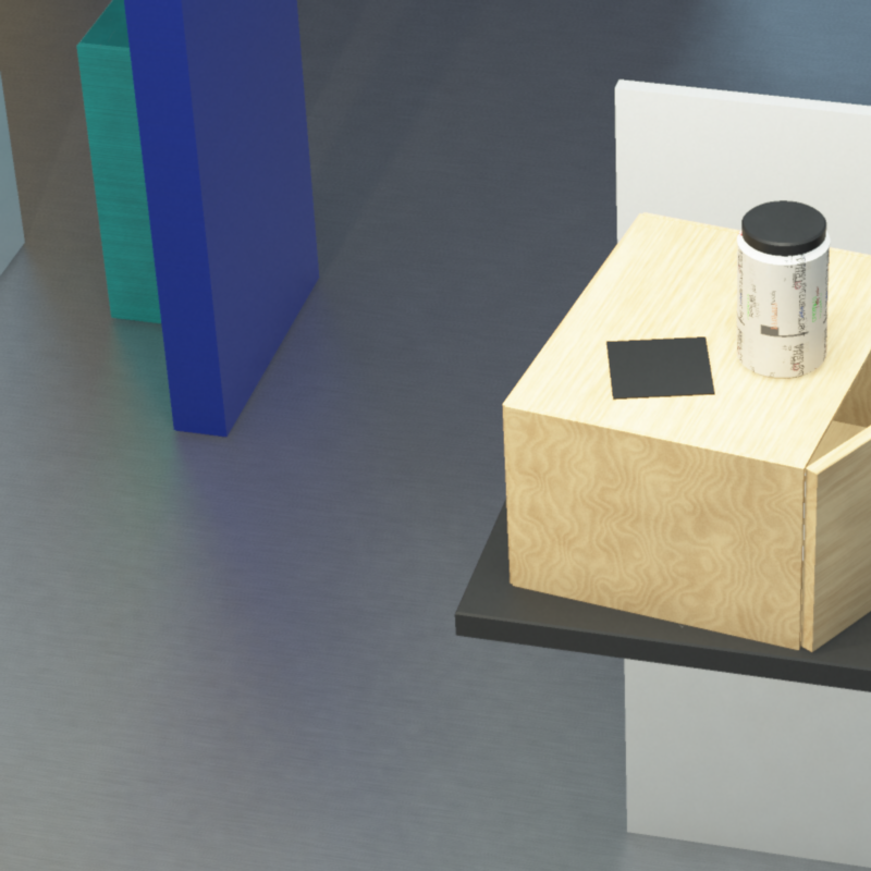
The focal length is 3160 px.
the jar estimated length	0.17 m
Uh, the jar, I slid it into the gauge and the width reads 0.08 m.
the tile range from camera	2.86 m
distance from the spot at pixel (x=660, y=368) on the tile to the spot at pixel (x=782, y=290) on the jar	0.15 m
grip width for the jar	0.08 m
